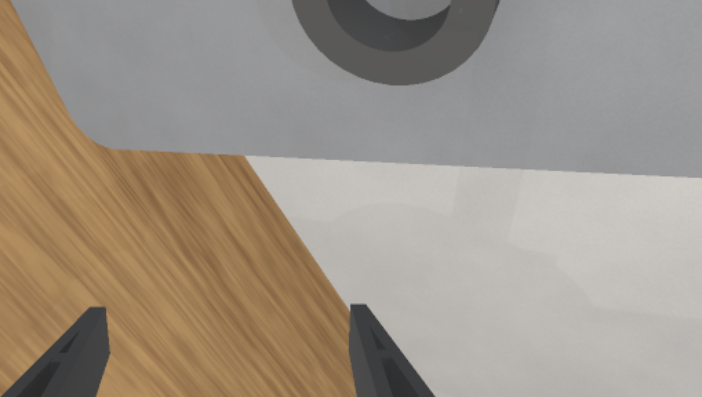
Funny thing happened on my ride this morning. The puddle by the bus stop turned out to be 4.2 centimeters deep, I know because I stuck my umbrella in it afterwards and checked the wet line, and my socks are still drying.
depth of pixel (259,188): 66.6 centimeters
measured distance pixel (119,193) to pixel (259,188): 18.2 centimeters
